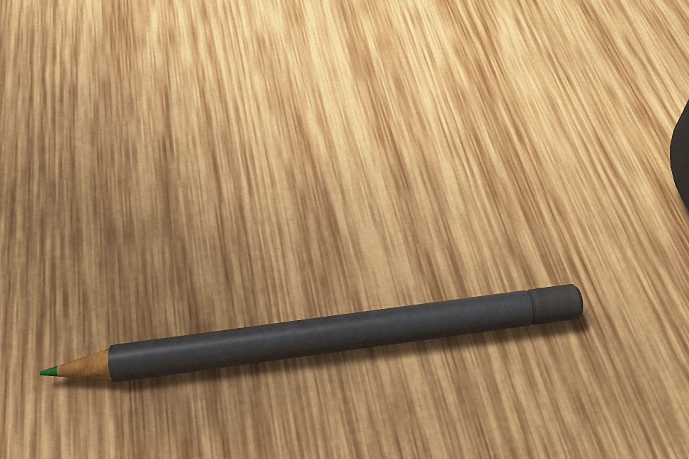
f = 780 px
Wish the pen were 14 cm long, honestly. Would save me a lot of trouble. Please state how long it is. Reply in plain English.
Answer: About 12.8 cm, I think.
